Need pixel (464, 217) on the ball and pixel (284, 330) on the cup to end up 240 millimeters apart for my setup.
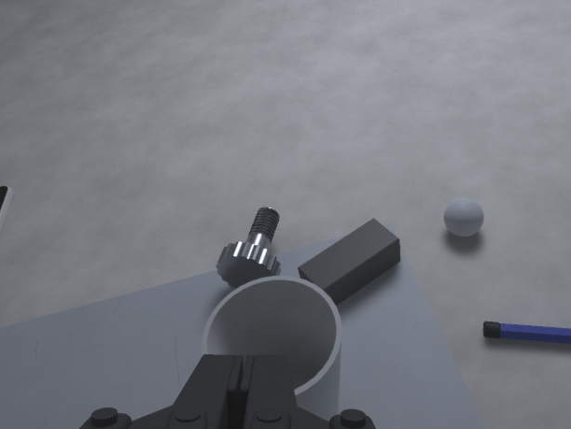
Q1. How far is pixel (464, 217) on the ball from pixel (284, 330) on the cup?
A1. 166 millimeters

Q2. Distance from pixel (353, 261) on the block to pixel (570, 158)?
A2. 224 millimeters

